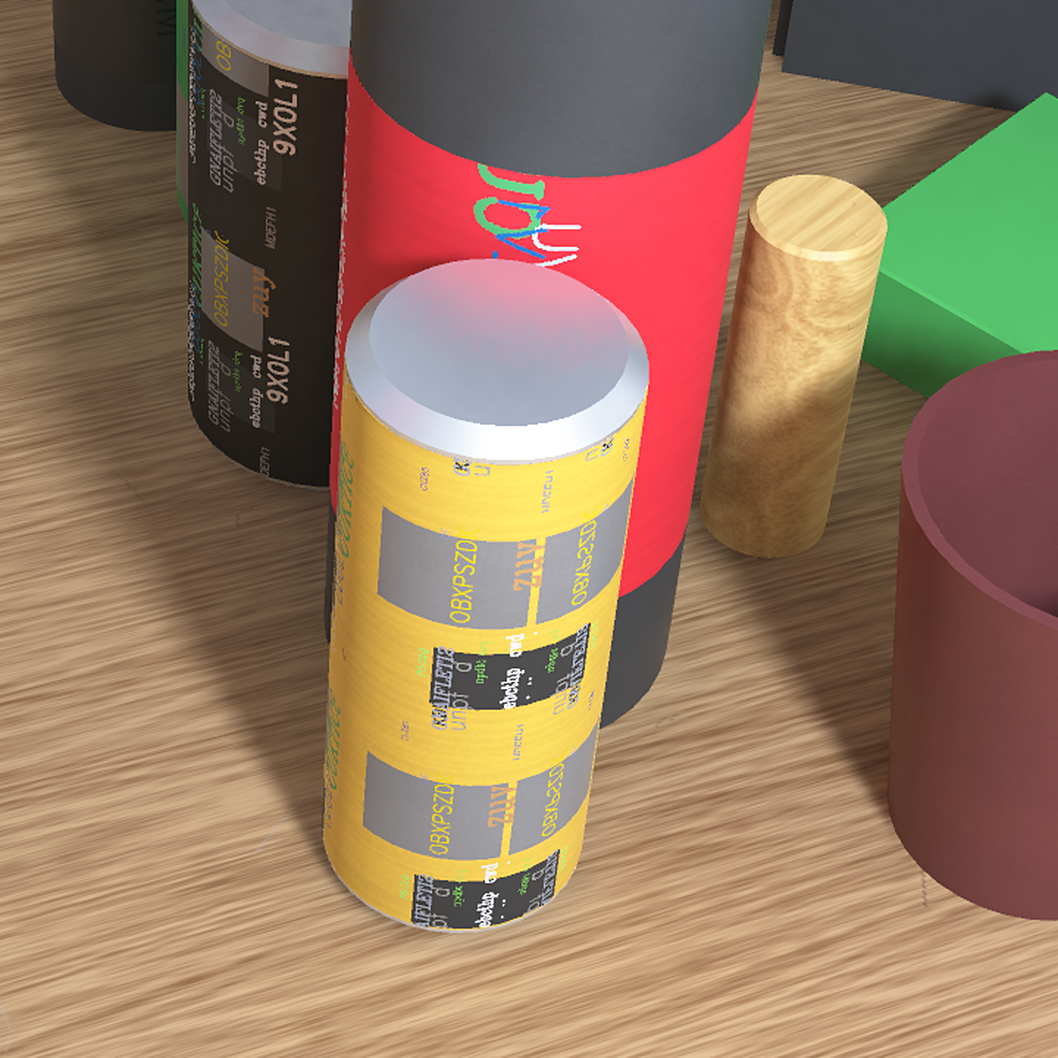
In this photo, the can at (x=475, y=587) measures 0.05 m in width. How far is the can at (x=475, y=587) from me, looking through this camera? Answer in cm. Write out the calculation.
Real size = 5.0 cm, as given
Edges: (333, 587), (616, 604)
Size in pixels = √((616 − 333)² + (604 − 587)²) = 284 px
Focal length ≈ 2910 px
Depth = focal length × real size / size in pixels = 2910 × 5.0 / 284 = 51.2 cm
